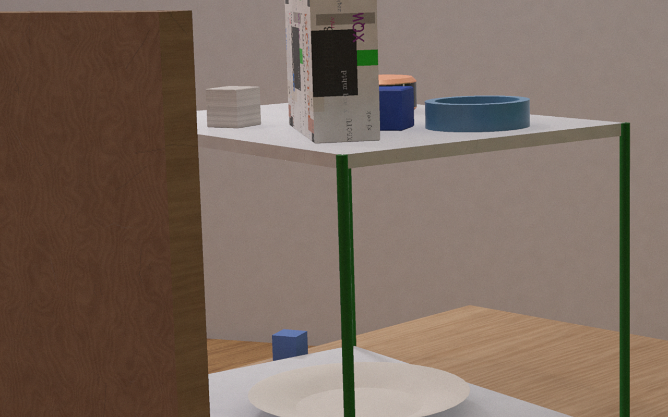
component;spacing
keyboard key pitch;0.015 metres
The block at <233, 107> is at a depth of 1.38 metres.
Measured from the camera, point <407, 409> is 1.46 metres away.
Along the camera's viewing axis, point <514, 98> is 1.35 metres out.
